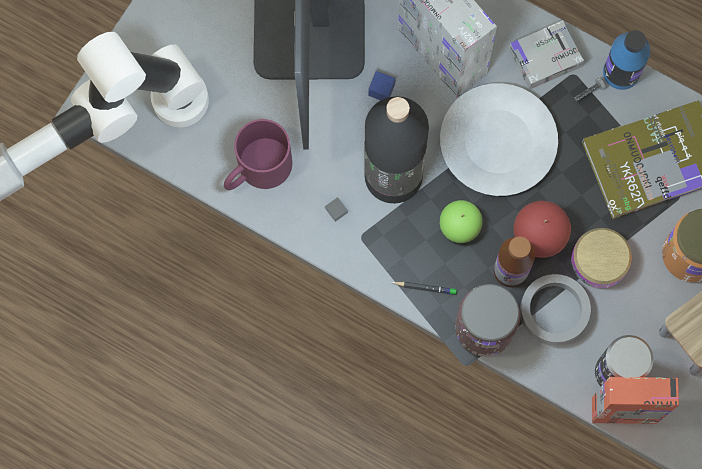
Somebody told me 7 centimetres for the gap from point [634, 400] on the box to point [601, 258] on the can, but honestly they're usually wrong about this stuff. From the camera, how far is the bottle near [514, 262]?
~232 centimetres
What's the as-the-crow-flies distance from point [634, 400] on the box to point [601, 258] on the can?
~27 centimetres
